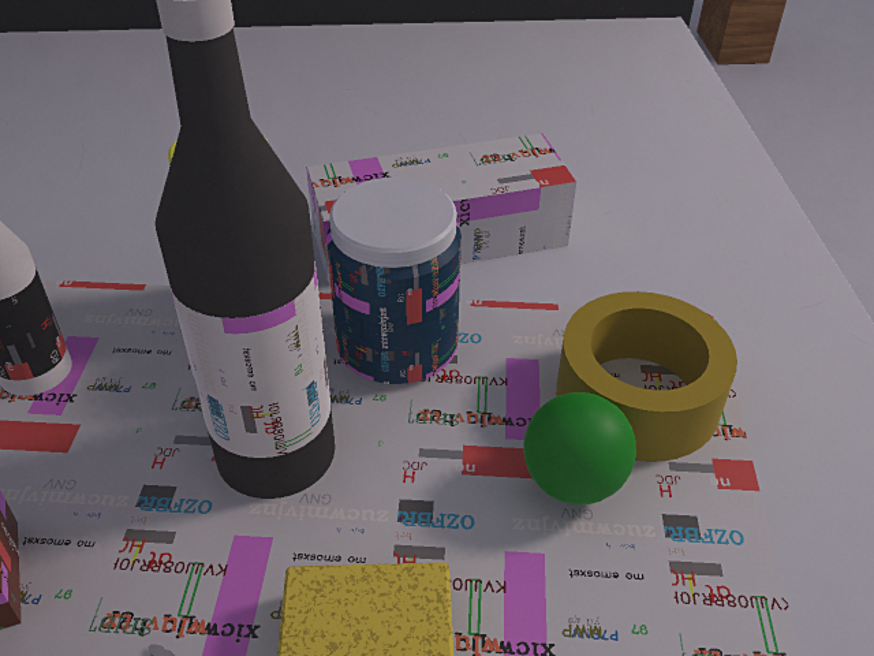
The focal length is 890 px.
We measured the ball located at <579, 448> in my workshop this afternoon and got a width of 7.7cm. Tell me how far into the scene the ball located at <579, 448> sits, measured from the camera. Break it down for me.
Actual span ≈ 7.7 cm (as stated)
Edge pixels: (523, 448), (635, 448)
Span in the image = 635 - 523 = 112 px
Distance from the camera = focal length * actual span / span in the image = 890 * 7.7 / 112 = 61.2 cm
